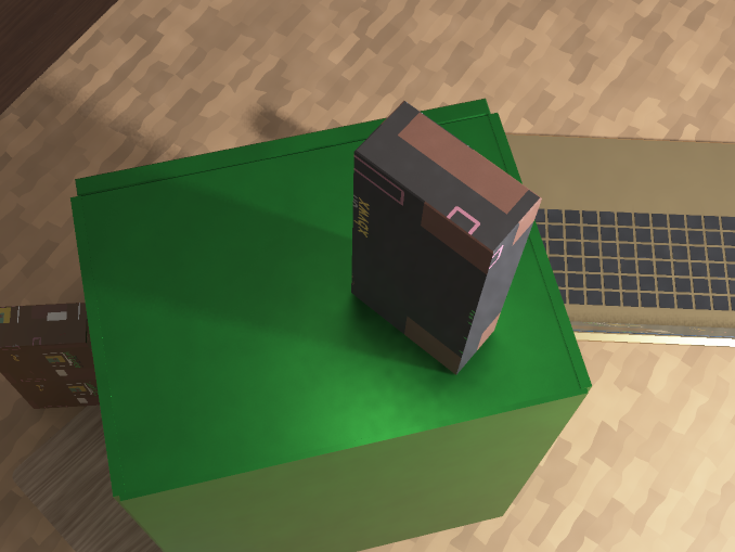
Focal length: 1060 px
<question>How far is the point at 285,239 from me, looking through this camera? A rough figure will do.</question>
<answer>0.71 metres.</answer>
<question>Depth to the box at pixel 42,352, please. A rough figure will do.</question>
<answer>0.92 metres.</answer>
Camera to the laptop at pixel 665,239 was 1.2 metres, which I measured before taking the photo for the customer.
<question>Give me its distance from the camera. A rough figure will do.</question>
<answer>1.2 metres.</answer>
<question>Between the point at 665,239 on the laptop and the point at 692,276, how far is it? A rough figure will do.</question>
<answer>0.05 metres.</answer>
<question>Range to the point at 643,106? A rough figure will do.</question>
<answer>1.29 metres.</answer>
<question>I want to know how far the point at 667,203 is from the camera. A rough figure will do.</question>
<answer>1.22 metres.</answer>
